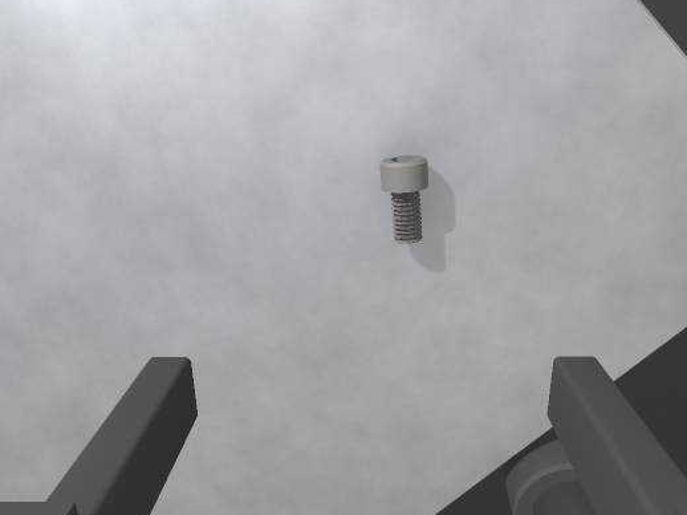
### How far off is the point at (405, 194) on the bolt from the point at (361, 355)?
Approximately 0.137 meters.

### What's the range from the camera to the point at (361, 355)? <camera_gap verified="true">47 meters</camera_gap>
Roughly 0.448 meters. The 47 meters figure must have the wrong number or unit.

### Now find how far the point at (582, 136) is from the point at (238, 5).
Approximately 0.235 meters.

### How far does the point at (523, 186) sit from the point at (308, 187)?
Approximately 0.146 meters.

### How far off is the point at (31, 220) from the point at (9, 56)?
Approximately 0.113 meters.

